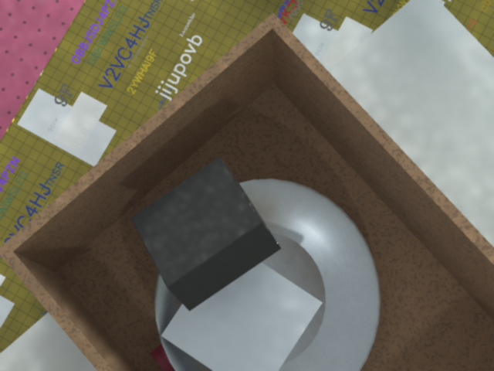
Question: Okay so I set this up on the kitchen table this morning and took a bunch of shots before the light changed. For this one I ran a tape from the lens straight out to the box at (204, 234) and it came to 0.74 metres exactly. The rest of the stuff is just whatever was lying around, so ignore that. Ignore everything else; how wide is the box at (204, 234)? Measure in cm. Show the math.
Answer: Distance = 74.0 cm (from the question)
Opposite edges: (156, 267), (251, 202)
Span in pixels = sqrt((251 - 156)**2 + (267 - 202)**2) = 115 px
Focal length ~ 1080 px
Physical span = distance * span in pixels / focal length = 74.0 * 115 / 1080 = 7.9 cm
